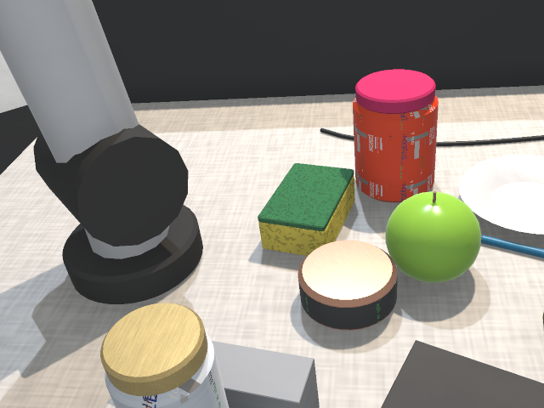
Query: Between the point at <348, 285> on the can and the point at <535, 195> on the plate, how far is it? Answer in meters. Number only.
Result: 0.258
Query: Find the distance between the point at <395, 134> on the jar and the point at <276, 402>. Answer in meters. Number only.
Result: 0.304
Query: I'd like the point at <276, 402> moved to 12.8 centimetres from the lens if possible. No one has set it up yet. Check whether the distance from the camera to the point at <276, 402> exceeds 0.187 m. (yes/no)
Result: Yes
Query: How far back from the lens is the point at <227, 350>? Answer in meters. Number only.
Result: 0.413
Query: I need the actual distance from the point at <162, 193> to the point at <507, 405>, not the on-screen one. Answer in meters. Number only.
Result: 0.319
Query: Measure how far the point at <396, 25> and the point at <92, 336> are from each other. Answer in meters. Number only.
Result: 0.58
